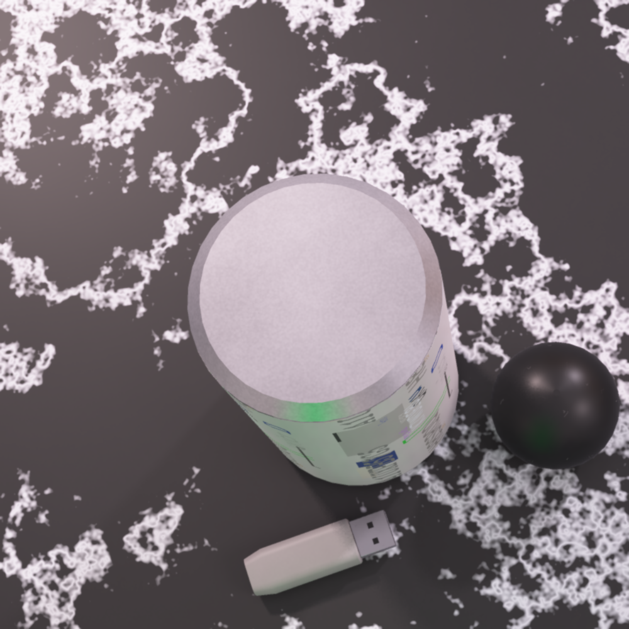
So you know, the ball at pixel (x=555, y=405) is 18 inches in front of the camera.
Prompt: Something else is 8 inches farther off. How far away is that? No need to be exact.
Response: 26 inches

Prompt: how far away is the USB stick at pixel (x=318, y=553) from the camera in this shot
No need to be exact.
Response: 19 inches

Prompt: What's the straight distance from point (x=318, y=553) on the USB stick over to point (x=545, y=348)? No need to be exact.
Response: 4 inches

